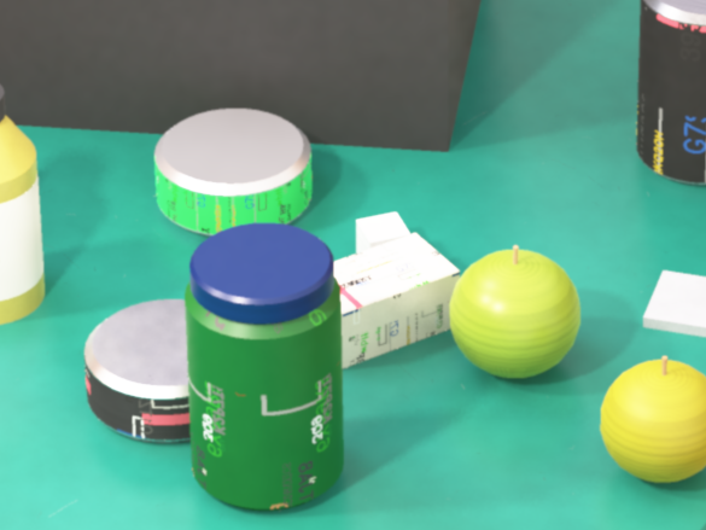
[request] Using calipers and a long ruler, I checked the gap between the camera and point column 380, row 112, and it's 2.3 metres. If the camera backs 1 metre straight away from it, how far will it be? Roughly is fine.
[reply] 3.3 metres
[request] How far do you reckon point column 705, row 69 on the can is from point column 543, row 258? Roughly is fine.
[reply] around 0.2 metres
